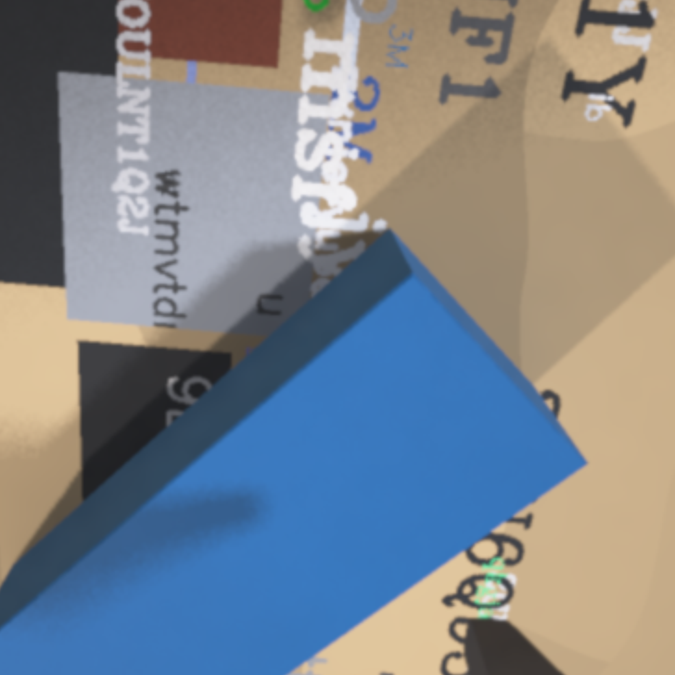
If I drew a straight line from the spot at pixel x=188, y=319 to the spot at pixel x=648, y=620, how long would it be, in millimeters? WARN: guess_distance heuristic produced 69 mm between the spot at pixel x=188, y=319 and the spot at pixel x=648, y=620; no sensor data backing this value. 124 mm
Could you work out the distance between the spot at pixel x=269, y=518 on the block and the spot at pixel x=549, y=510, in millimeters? 68 mm
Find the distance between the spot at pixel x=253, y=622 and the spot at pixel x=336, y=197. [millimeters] 77 mm
